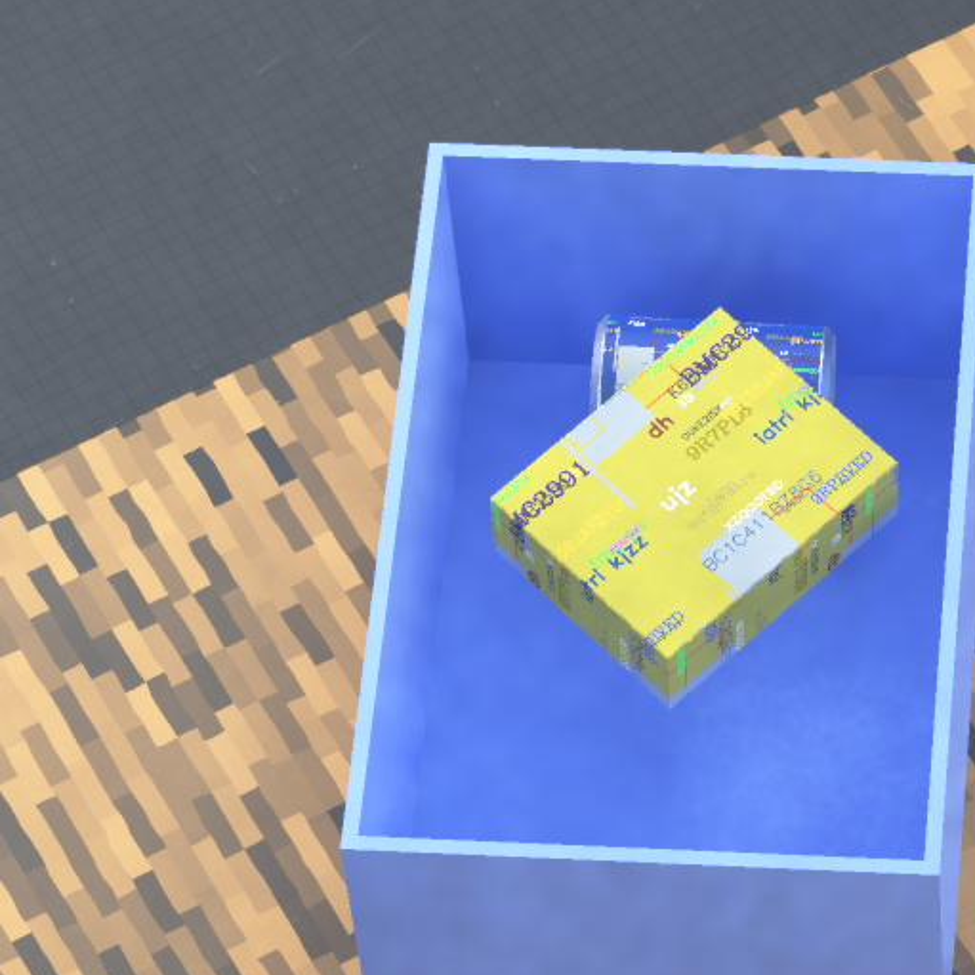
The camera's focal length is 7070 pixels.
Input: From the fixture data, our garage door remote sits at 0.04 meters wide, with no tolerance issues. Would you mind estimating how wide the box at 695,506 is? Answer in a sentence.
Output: I'd put it at 0.15 meters.
